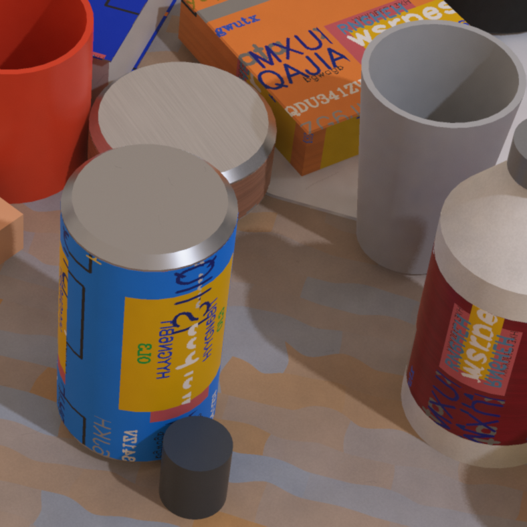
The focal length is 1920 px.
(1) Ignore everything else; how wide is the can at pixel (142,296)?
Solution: 64 mm
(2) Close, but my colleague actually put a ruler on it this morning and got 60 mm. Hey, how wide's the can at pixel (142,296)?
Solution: 60 mm
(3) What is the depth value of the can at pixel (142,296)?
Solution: 659 mm
